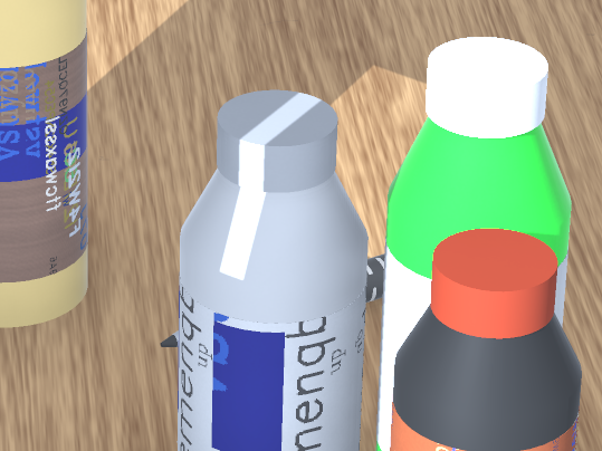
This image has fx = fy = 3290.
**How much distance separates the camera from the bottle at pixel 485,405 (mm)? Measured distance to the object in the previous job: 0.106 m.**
780

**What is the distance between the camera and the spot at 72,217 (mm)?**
935

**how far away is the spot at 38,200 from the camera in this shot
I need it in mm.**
923

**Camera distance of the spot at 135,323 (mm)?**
945

